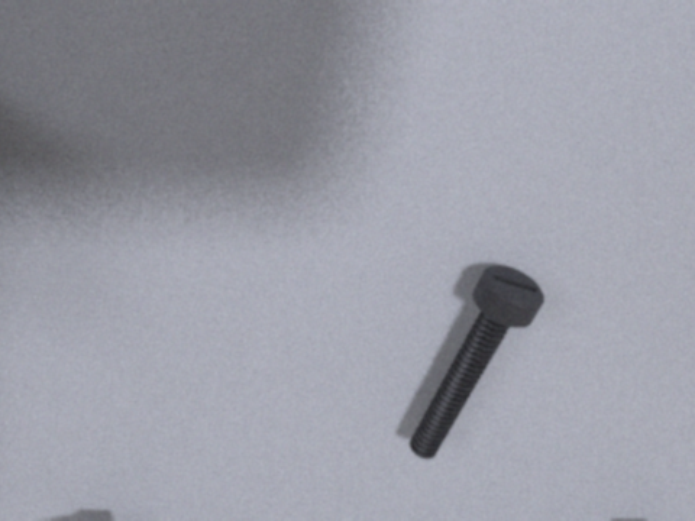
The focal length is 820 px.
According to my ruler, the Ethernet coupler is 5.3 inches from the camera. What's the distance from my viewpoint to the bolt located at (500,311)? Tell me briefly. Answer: Looks like 3.6 inches.
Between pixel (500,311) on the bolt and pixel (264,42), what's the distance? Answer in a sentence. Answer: It comes to 1.5 inches.
